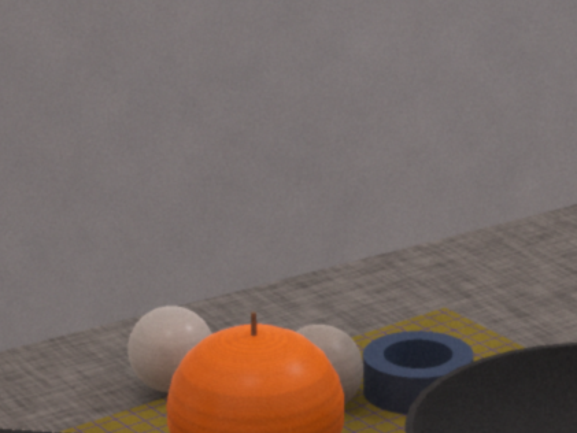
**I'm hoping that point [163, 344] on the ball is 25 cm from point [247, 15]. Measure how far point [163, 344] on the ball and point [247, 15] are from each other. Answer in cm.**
~40.1 cm.

